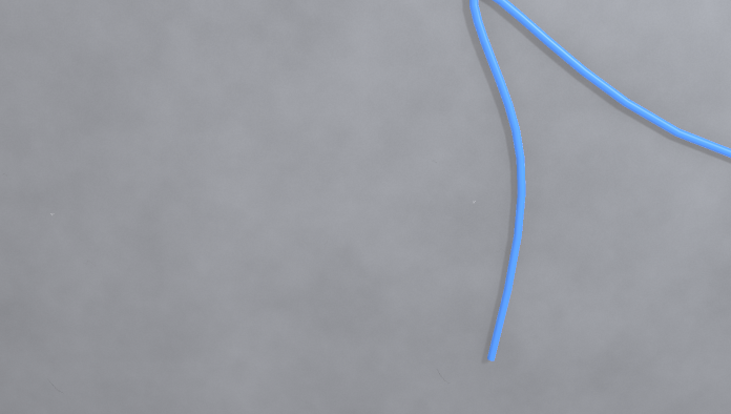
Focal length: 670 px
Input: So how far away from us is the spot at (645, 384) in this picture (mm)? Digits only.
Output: 446
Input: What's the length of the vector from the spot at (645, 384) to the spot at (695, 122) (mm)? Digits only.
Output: 176
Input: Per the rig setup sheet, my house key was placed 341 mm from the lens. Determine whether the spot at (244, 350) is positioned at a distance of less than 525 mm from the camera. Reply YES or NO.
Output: YES
